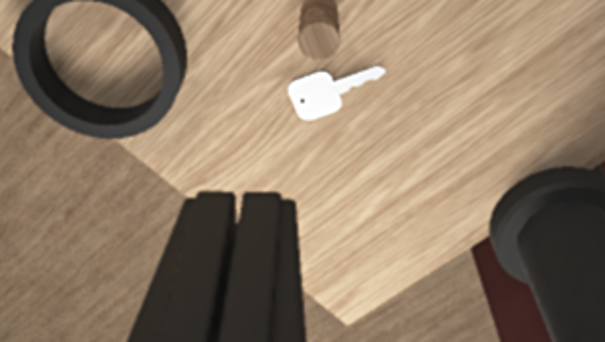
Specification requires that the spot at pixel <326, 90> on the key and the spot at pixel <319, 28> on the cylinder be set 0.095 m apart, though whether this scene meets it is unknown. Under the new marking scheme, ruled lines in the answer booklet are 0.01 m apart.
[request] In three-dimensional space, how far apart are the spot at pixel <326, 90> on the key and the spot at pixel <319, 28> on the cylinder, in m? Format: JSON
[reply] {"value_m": 0.07}
